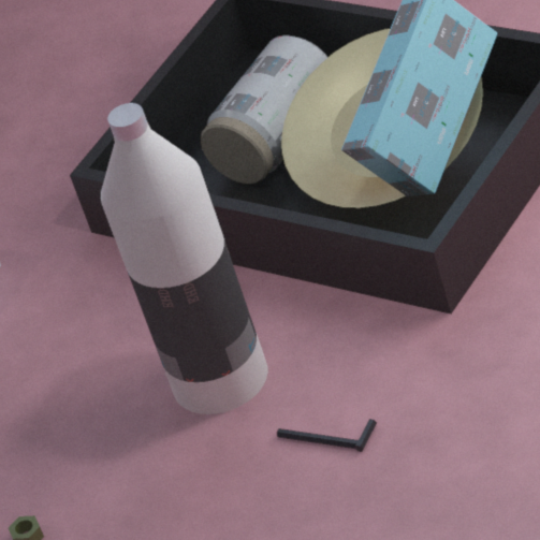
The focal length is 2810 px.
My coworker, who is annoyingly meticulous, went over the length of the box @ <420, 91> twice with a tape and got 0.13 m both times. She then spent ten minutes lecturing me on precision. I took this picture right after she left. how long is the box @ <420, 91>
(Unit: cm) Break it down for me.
Real size ≈ 13.0 cm (as stated)
Answer: 13.0 cm
